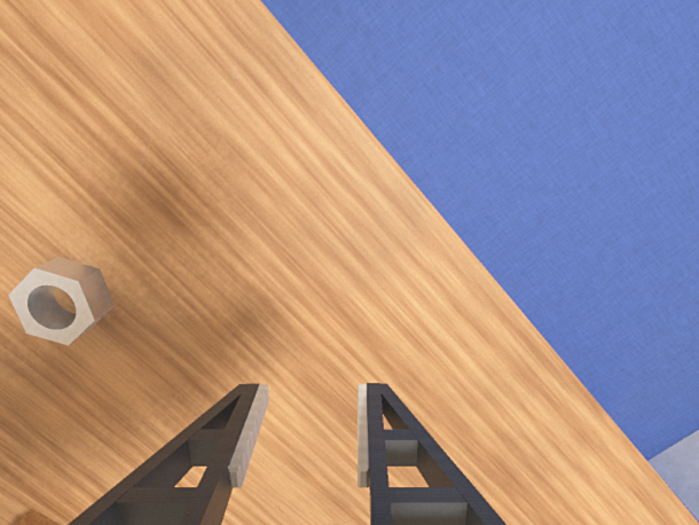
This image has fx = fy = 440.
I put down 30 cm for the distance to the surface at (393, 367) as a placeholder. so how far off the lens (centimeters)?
Approximately 21.7 centimeters
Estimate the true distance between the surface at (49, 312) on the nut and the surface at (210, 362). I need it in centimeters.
Approximately 7.5 centimeters
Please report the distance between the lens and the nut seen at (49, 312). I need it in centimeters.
Approximately 20.3 centimeters
